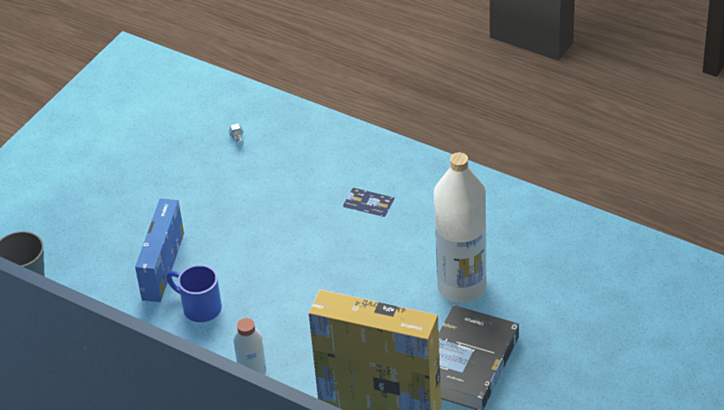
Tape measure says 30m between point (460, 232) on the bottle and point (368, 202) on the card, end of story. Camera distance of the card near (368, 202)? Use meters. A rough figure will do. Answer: approx. 3.5m
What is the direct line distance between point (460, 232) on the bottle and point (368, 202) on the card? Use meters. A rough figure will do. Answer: That 30m doesn't fit this picture. I'd estimate 0.4m.
